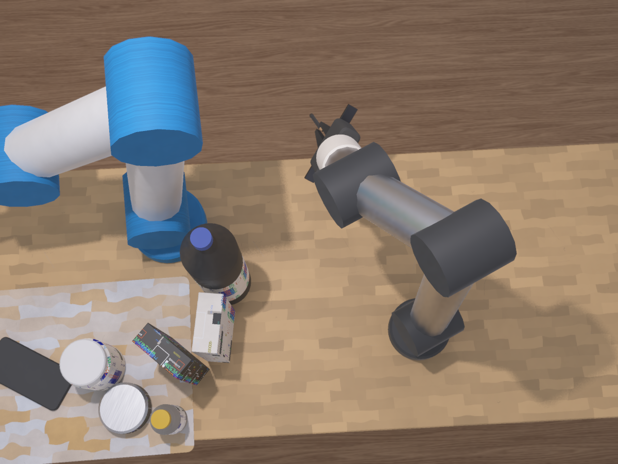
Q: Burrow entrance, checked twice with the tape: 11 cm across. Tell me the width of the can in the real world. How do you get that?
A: Depth ≈ 117.1 cm
Endpoints: (98, 408), (151, 408)
Apparent span = 151 - 98 = 53 px
Focal length ≈ 690 px
Actual span = depth × apparent span / focal length = 117.1 × 53 / 690 = 9.0 cm
